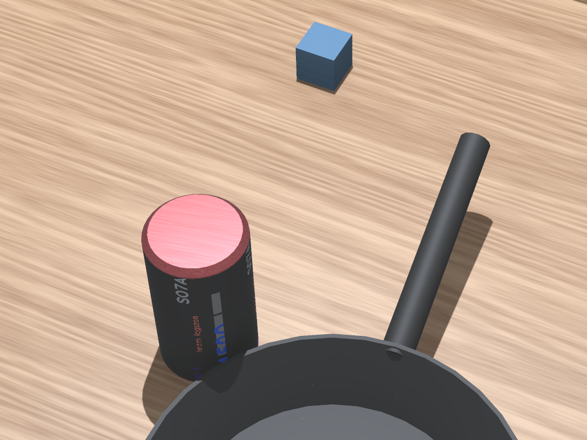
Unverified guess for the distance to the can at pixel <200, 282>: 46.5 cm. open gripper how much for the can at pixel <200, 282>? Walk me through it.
Distance from the camera ≈ 89.8 cm
Endpoints: (151, 295), (253, 277)
Size in the image = √((253 − 151)² + (295 − 277)²) = 104 px
Focal length ≈ 1450 px
Physical size = distance from the camera × size in the image / focal length = 89.8 × 104 / 1450 = 6.4 cm
